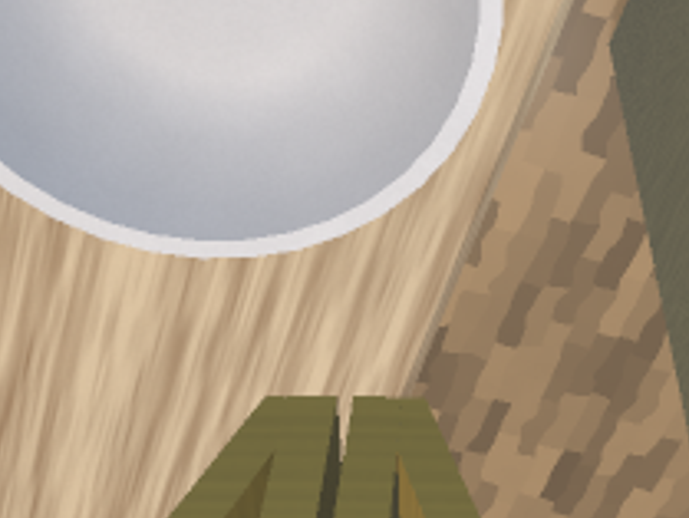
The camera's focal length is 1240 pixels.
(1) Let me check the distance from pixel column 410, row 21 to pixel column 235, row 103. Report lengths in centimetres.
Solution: 3.1 cm
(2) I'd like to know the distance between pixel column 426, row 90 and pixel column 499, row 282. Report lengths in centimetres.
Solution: 119.4 cm
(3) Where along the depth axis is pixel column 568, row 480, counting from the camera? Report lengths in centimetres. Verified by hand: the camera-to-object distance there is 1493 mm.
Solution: 149.3 cm
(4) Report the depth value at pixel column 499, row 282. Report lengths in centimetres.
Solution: 133.6 cm
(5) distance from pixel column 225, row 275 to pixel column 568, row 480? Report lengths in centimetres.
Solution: 134.5 cm
